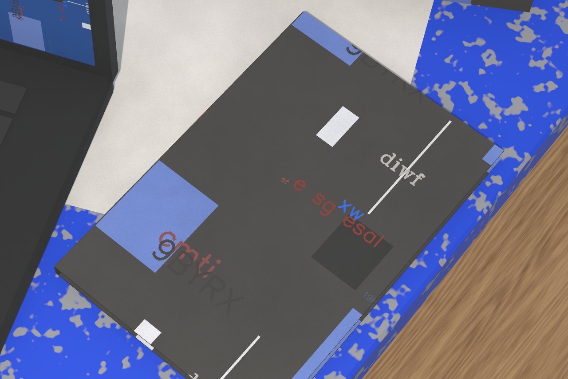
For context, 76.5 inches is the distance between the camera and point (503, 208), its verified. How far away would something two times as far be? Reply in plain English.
That comes to 153 inches.
